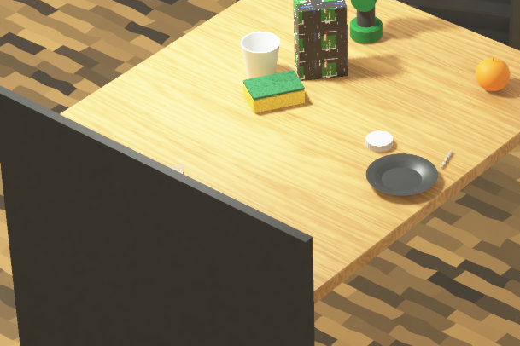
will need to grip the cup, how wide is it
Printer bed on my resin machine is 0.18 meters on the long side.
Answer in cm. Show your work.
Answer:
Distance ≈ 491.4 cm
Edge pixels: (243, 57), (278, 50)
Span in the image = √((278 - 243)² + (57 - 50)²) = 36 px
Focal length ≈ 2400 px
Real span = distance × span in the image / focal length = 491.4 × 36 / 2400 = 7.4 cm
